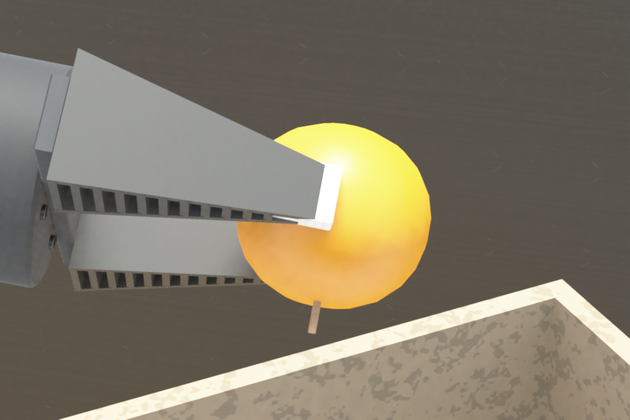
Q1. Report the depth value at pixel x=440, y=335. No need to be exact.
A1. Roughly 16 in.

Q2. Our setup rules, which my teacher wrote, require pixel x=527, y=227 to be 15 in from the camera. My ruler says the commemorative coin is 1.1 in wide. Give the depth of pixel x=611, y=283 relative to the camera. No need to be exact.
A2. Roughly 35 in from the viewpoint.

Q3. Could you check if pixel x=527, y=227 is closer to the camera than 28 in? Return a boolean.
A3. False

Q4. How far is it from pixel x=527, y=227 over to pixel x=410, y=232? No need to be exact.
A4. 14 in

